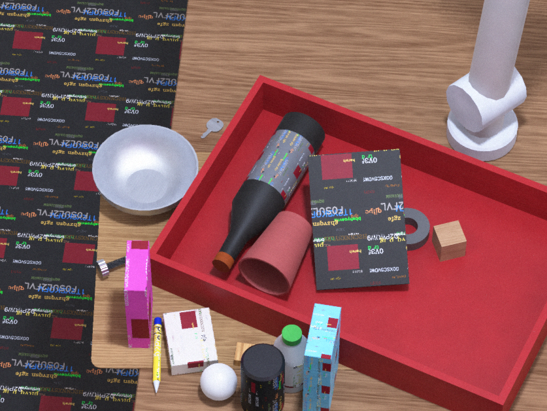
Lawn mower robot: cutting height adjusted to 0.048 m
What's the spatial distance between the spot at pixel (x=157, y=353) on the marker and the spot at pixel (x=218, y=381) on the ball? Around 0.13 m
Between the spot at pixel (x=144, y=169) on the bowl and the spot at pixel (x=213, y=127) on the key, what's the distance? Around 0.14 m
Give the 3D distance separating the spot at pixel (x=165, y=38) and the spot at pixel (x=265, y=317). Around 1.42 m
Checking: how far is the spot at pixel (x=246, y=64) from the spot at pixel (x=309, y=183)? Around 0.27 m
